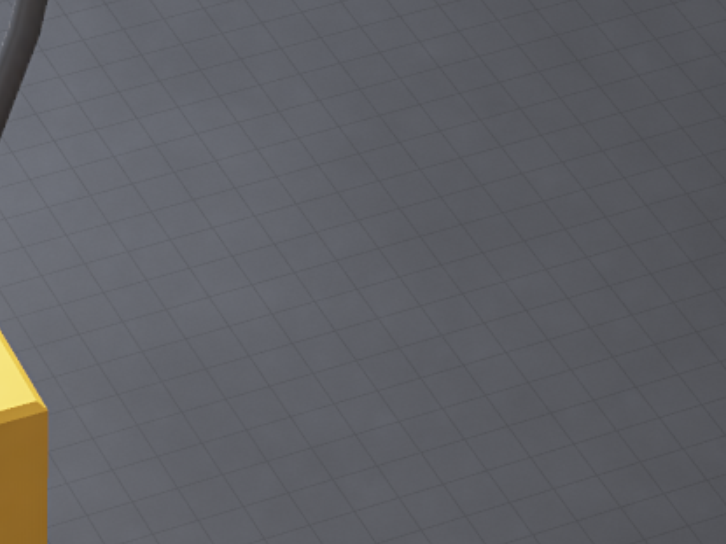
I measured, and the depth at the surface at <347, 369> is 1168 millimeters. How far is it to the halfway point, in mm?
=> 584 millimeters
